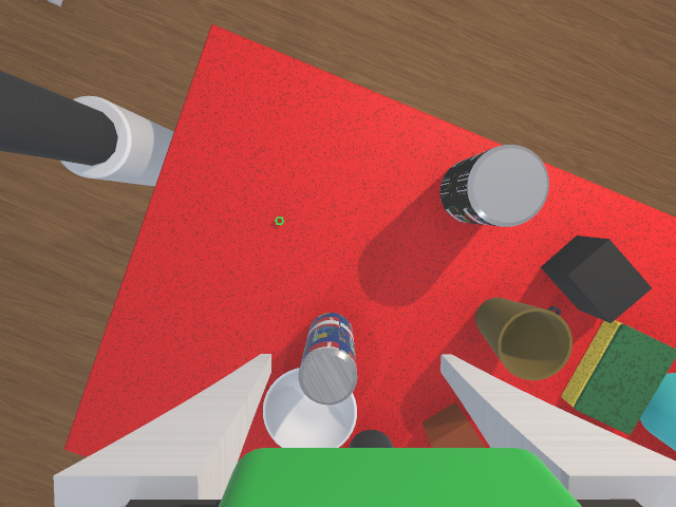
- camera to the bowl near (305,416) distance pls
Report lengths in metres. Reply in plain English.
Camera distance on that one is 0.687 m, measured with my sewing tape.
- It's 0.687 m.
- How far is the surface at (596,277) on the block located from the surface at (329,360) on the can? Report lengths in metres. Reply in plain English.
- It comes to 0.406 m.
